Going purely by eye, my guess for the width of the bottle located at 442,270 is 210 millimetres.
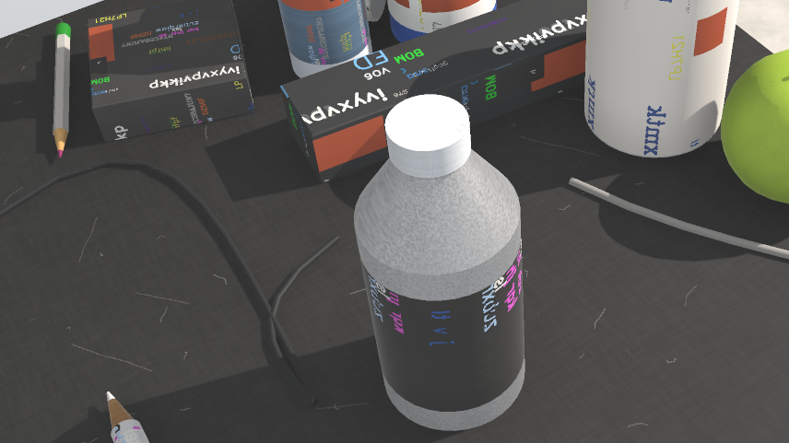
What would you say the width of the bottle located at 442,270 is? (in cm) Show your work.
Depth ≈ 44.2 cm
Opposite edges: (361, 265), (520, 259)
Size in the image = sqrt((520 - 361)^2 + (265 - 259)^2) = 159 px
Focal length ≈ 1150 px
Actual size = depth * size in the image / focal length = 44.2 * 159 / 1150 = 6.1 cm
